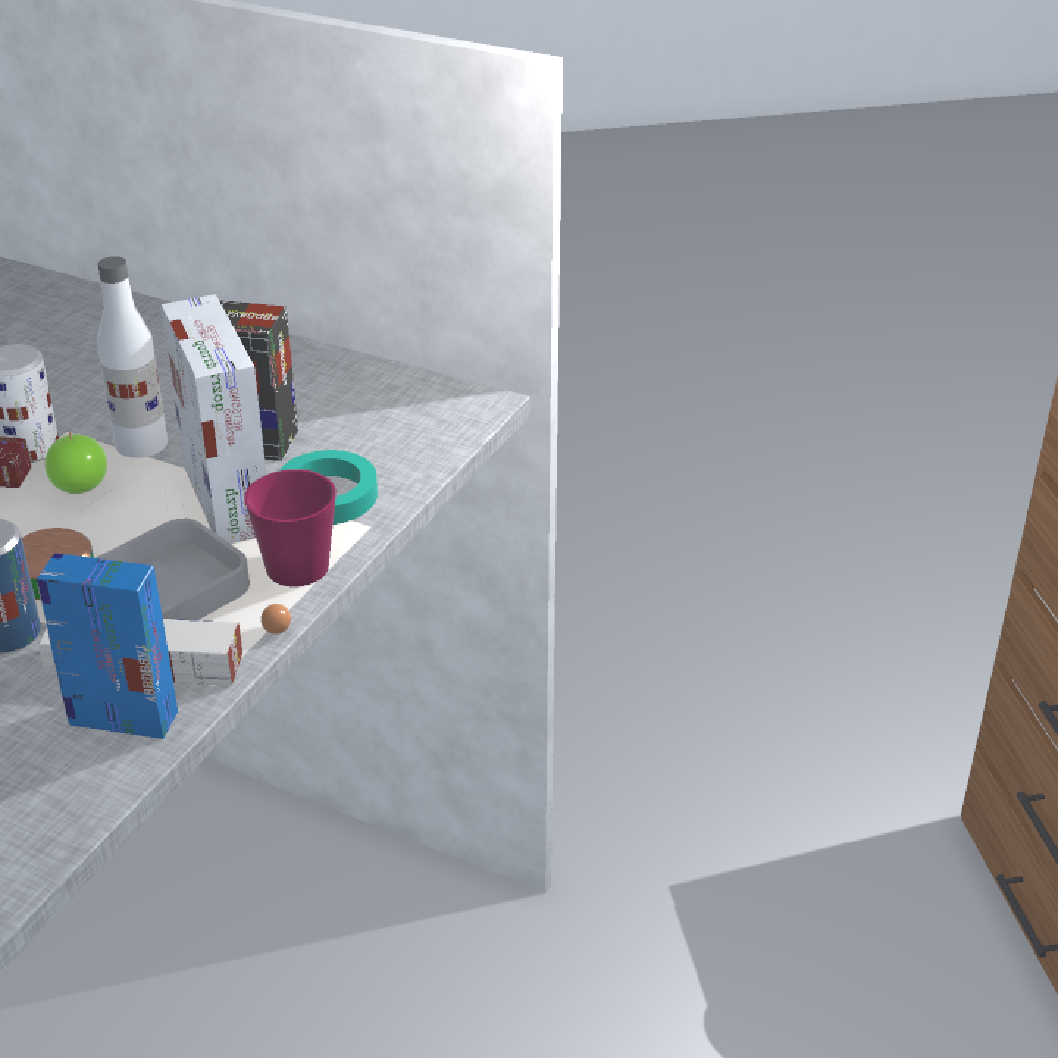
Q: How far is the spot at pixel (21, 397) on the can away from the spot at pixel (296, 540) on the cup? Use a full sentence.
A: The segment joining the spot at pixel (21, 397) on the can and the spot at pixel (296, 540) on the cup has a length of 0.4 meters.
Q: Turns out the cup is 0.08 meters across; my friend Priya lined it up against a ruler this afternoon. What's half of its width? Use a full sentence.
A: It works out to 0.04 meters.
